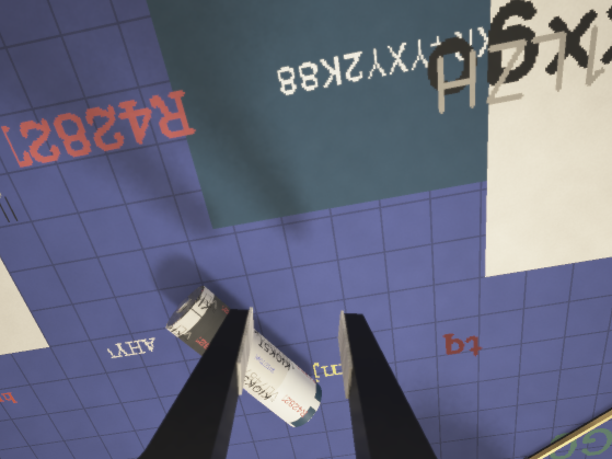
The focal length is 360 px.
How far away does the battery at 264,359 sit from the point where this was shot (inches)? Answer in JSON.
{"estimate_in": 5.6}
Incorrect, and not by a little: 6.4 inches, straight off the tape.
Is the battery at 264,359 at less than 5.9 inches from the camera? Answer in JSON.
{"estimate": false}
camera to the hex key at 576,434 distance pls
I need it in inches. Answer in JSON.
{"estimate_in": 8.2}
